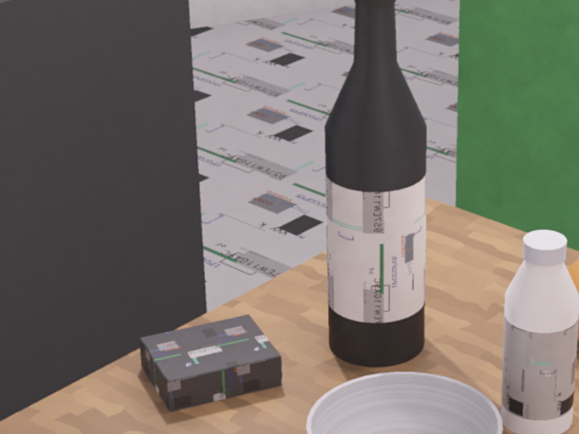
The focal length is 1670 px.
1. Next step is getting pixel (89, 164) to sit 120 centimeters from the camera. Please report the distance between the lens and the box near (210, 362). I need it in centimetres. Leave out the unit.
125
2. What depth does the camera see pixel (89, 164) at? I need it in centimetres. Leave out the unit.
167.8
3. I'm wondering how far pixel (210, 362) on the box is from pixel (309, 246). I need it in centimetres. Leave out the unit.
207.5
